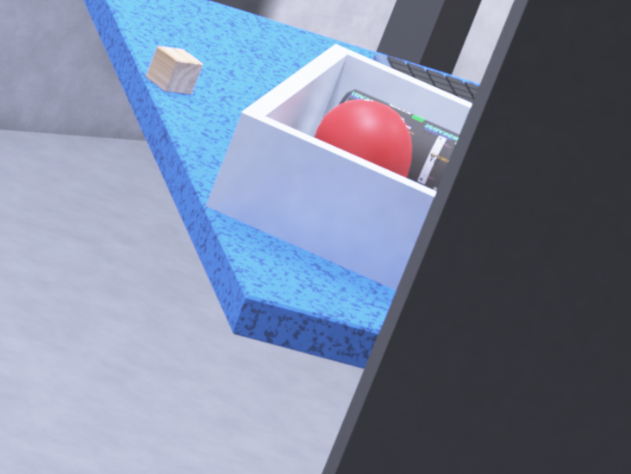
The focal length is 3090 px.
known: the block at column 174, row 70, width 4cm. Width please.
Using the given value, 4cm.
